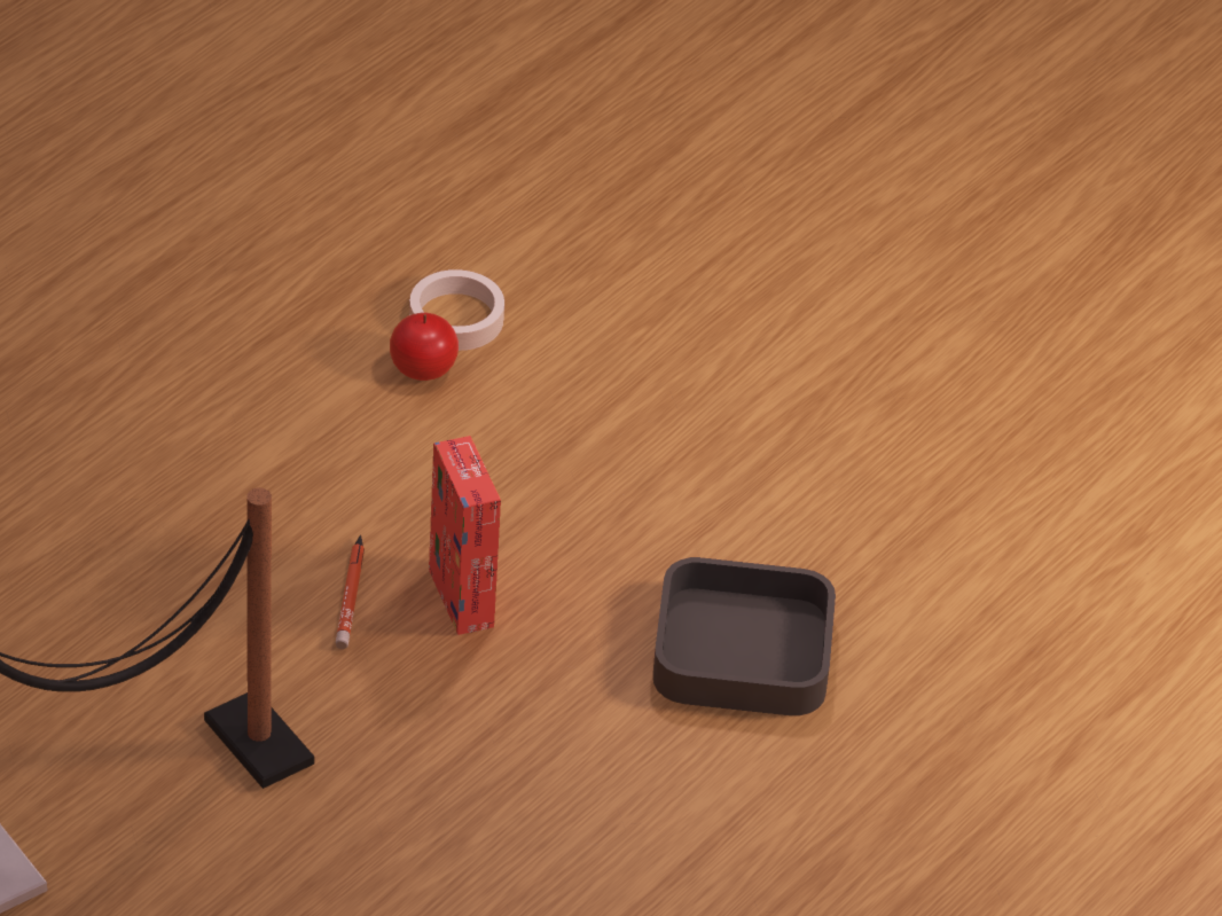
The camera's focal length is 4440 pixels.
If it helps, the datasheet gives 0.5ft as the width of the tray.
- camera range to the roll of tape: 13.9ft
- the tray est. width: 0.5ft
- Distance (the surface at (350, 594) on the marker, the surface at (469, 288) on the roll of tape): 1.4ft
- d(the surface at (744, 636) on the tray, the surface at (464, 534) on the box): 0.9ft
